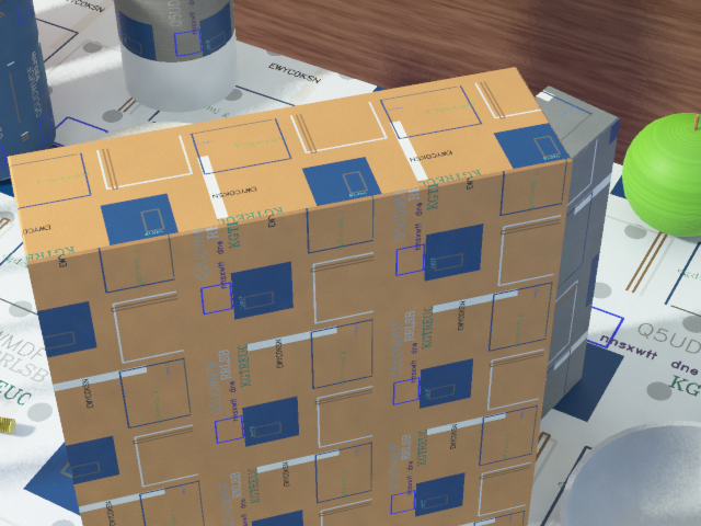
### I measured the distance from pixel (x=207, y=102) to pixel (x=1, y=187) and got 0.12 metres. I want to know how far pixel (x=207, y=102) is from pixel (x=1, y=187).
0.12 metres

